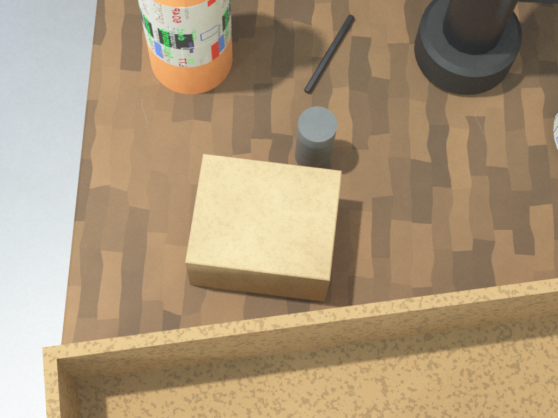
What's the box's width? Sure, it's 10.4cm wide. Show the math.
Actual span: about 10.4 cm (as stated)
No estimate is needed, so the answer is 10.4 cm.
